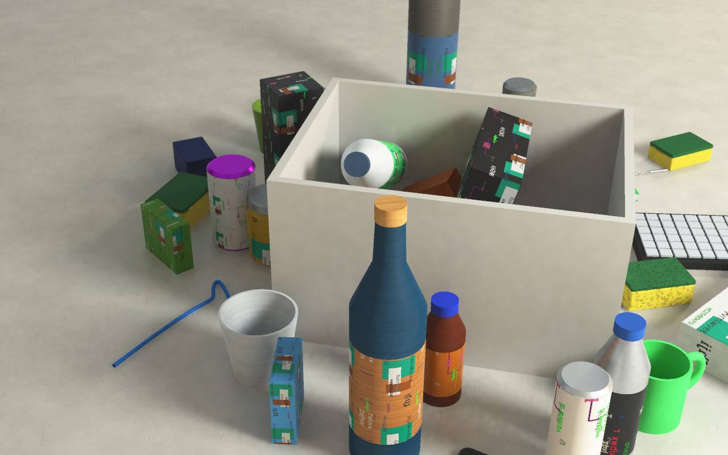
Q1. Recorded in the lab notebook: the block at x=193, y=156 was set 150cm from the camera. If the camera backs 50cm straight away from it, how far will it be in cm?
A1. 200cm

